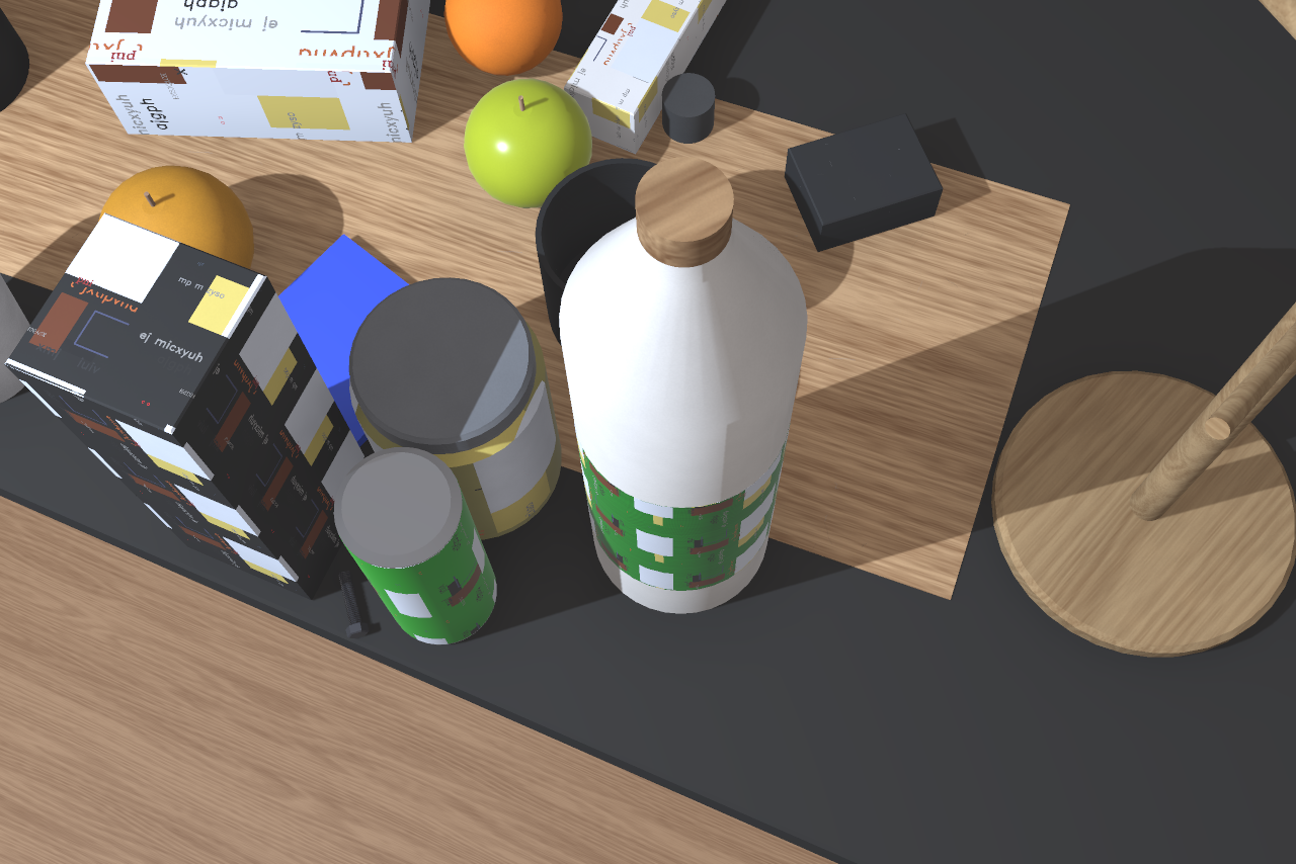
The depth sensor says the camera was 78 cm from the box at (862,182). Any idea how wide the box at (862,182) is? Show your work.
Depth = 78.0 cm (as stated)
Endpoints: (795, 202), (929, 161)
Apparent size = sqrt((929 - 795)**2 + (202 - 161)**2) = 140 px
Focal length ~ 1440 px
Actual size = depth * apparent size / focal length = 78.0 * 140 / 1440 = 7.6 cm
